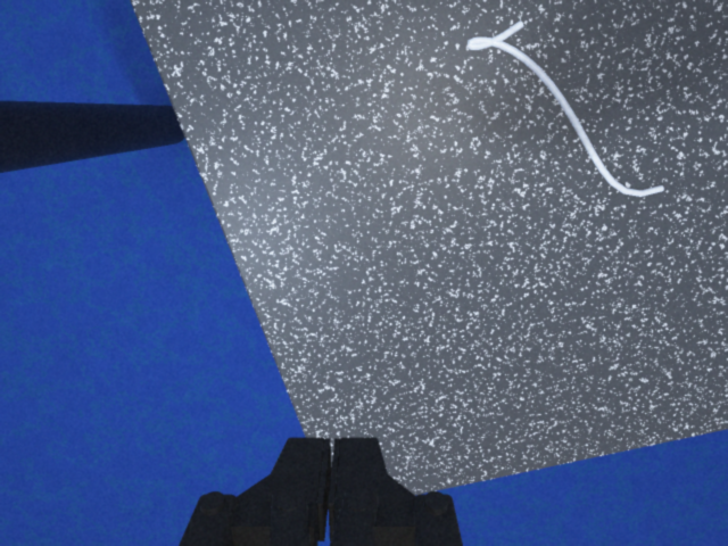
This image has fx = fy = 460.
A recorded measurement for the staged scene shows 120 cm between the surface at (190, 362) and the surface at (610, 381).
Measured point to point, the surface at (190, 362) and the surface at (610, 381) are 120 cm apart.
